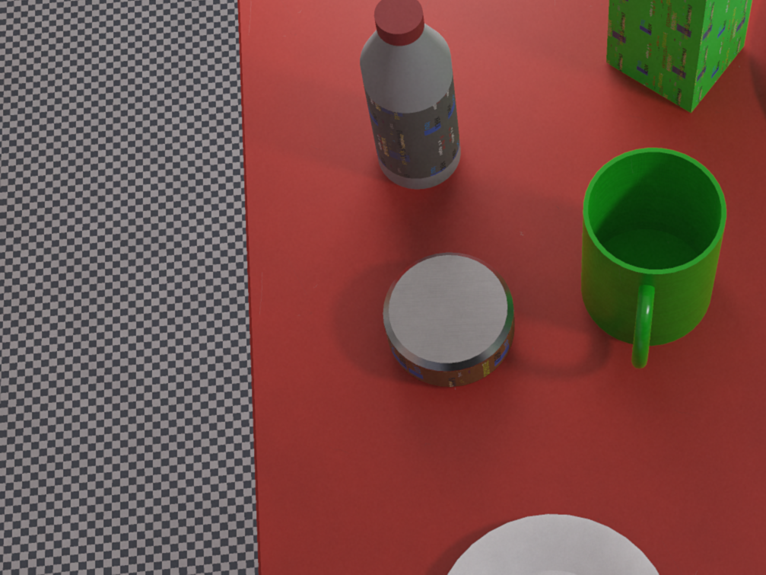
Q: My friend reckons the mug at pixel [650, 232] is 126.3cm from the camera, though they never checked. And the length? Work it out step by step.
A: Depth ≈ 106.6 cm
Edge pixels: (650, 345), (656, 147)
Span in the image = √((656 - 650)² + (345 - 147)²) = 198 px
Focal length ≈ 1660 px
True span = depth · span in the image / focal length = 106.6 · 198 / 1660 = 12.7 cm
